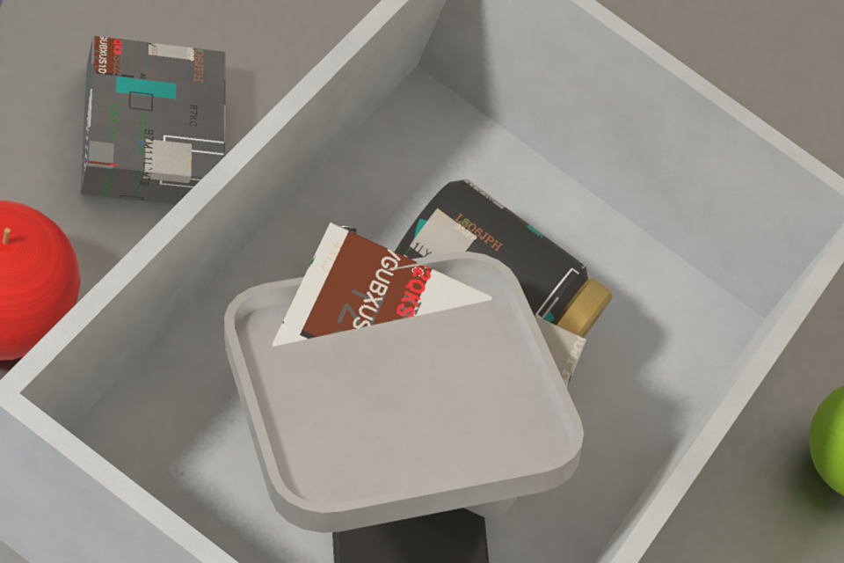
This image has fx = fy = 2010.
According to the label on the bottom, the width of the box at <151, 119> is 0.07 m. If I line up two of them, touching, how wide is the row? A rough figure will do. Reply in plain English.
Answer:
That comes to 0.14 m.
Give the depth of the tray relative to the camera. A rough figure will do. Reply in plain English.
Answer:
It's 0.86 m away.
